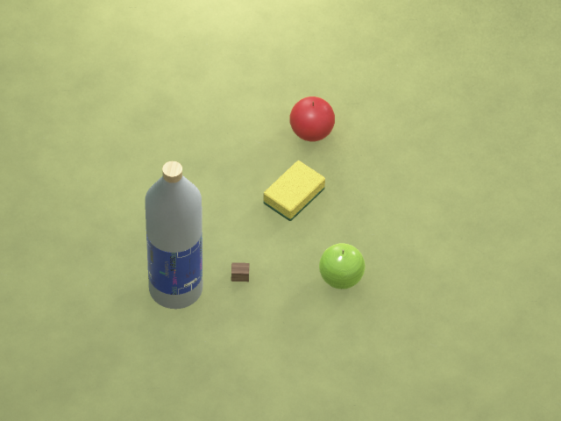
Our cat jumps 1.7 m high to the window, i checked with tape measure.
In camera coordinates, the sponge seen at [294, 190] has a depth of 3.9 m.
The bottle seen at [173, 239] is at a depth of 3.6 m.
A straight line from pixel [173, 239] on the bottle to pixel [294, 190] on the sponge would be 0.3 m long.
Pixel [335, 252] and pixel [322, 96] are 0.4 m apart.
